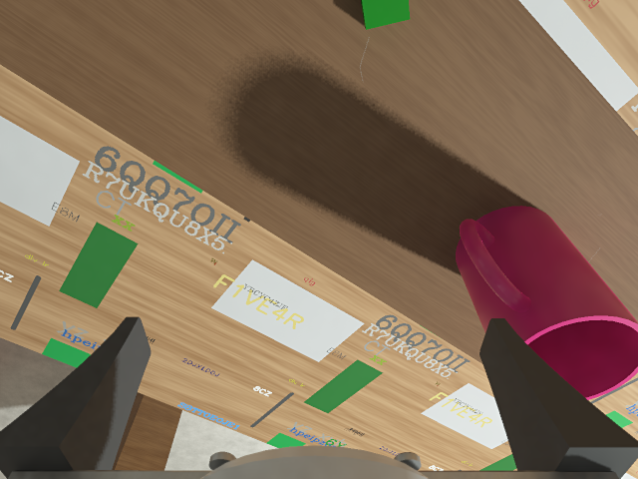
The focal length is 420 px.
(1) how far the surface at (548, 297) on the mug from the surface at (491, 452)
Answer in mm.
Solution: 345mm
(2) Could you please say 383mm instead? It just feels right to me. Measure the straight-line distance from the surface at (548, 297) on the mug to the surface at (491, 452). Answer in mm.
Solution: 345mm
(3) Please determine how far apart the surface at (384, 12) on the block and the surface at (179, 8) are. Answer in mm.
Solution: 109mm
